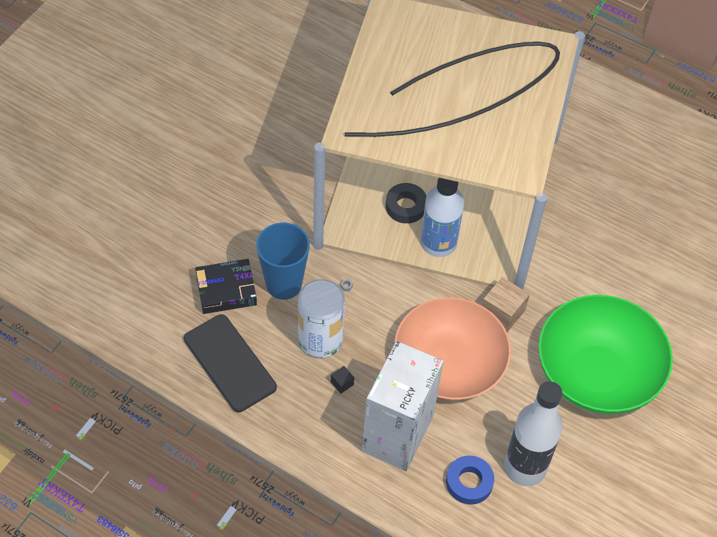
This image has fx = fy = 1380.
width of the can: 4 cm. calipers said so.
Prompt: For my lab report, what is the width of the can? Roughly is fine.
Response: 4 cm

